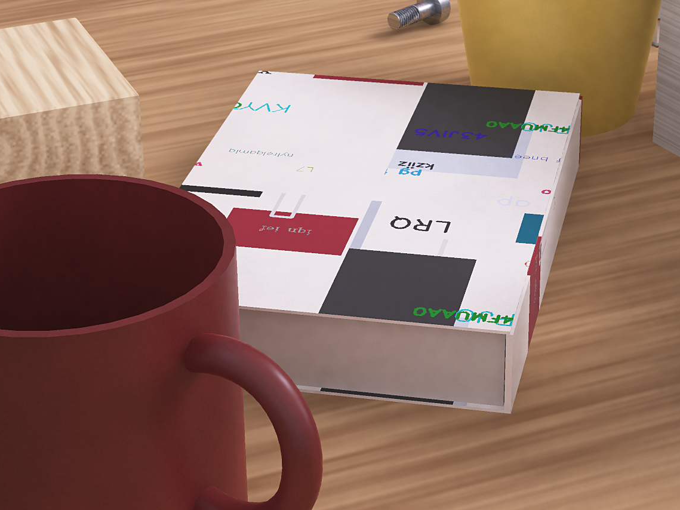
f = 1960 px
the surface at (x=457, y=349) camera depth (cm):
57.6
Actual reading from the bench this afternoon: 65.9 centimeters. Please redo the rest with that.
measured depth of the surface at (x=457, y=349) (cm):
65.9
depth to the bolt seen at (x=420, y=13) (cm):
97.5
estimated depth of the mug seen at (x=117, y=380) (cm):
54
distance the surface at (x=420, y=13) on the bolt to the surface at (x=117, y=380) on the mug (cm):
47.3
